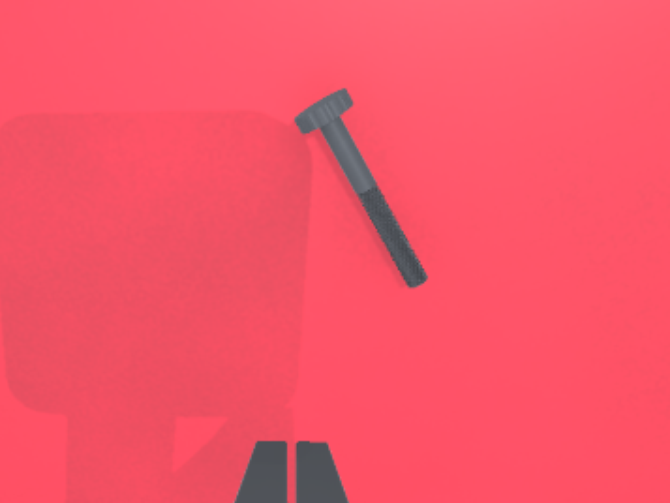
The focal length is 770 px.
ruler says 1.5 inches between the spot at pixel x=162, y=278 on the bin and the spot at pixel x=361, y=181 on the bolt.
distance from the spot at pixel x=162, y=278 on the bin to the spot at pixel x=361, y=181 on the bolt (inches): 1.5
